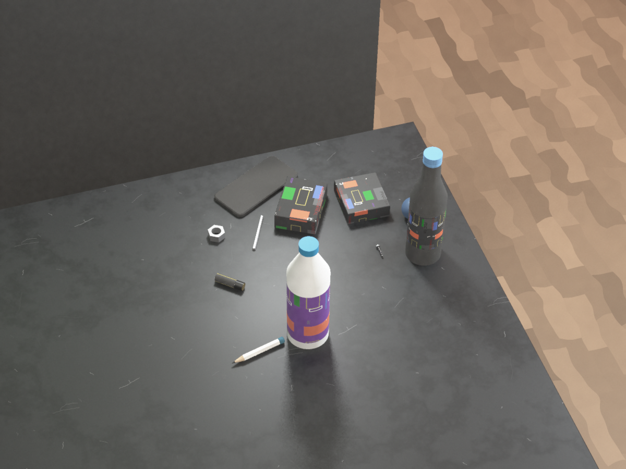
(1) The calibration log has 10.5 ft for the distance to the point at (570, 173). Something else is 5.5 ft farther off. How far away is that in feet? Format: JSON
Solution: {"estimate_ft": 16}
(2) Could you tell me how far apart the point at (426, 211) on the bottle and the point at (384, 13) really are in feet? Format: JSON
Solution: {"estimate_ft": 5.8}
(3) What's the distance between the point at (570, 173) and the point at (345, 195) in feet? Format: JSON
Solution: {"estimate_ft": 4.1}
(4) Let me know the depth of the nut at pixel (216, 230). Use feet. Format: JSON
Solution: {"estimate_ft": 6.7}
